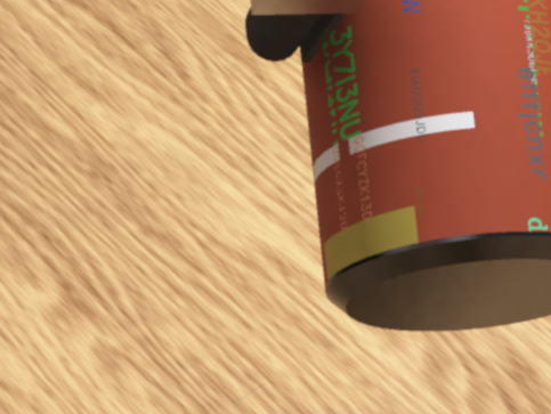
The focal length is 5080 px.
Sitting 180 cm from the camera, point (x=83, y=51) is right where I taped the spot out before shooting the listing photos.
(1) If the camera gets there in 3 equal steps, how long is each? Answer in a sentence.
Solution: Going by the figure you gave, it's 60 cm.
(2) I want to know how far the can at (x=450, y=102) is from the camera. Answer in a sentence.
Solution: Measured from the camera, the can at (x=450, y=102) is 135.2 cm away.
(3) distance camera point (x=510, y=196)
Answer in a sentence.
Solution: Along the camera's viewing axis, point (x=510, y=196) is 134.6 cm out.
